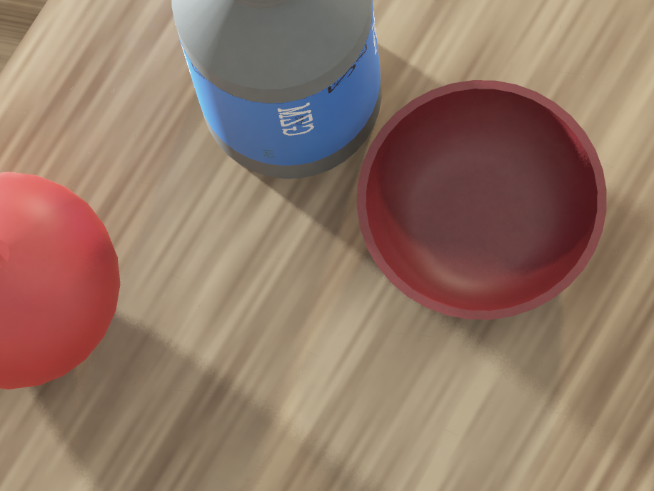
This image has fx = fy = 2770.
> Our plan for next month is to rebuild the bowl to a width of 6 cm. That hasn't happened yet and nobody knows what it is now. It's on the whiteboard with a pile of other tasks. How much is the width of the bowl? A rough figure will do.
8 cm
